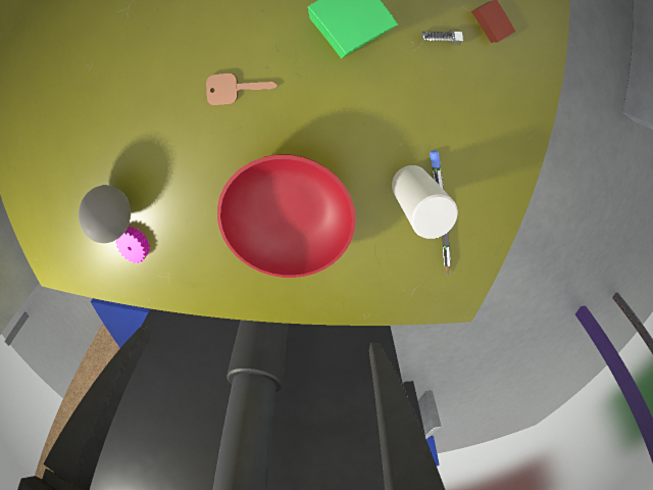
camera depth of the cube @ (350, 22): 0.128 meters.
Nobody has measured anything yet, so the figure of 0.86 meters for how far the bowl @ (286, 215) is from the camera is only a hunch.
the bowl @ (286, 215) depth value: 0.242 meters.
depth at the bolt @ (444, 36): 0.151 meters.
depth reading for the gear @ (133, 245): 0.246 meters.
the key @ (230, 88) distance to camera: 0.178 meters.
